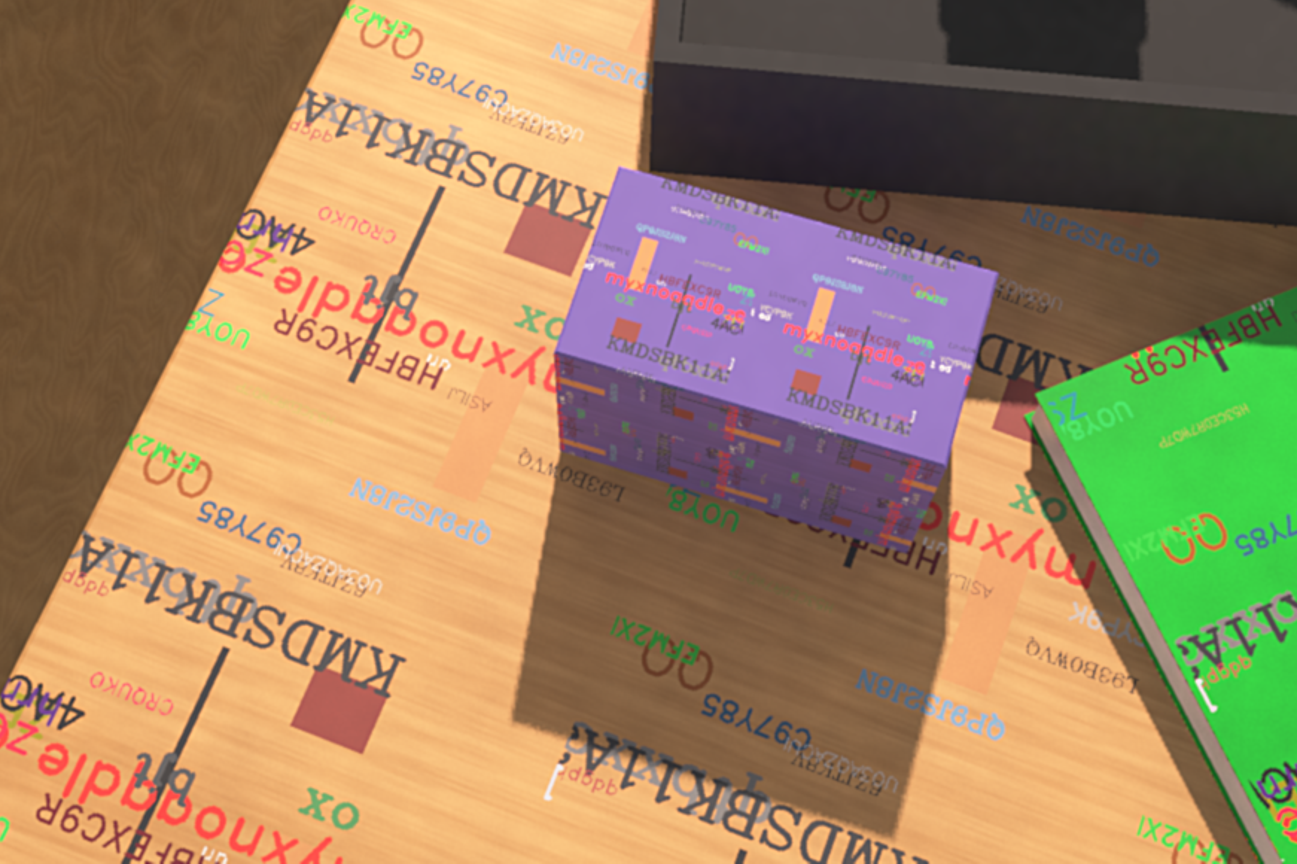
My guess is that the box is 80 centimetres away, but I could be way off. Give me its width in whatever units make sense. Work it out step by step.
Distance from the camera ≈ 60.5 cm
Edge pixels: (571, 304), (959, 415)
Span in pixels = sqrt((959 - 571)^2 + (415 - 304)^2) = 404 px
Focal length ≈ 2120 px
Real span = distance from the camera * span in pixels / focal length = 60.5 * 404 / 2120 = 11.5 cm
